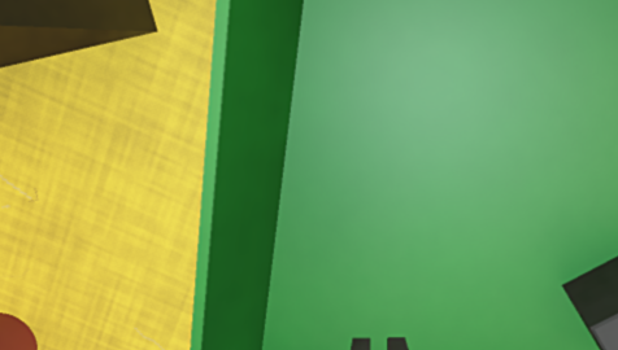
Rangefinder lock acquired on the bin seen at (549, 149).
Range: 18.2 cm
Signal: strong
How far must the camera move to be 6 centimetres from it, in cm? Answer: 12.2 centimetres
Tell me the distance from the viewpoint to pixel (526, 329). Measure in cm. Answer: about 19.8 centimetres
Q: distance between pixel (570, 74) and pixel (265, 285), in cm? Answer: about 12.8 centimetres
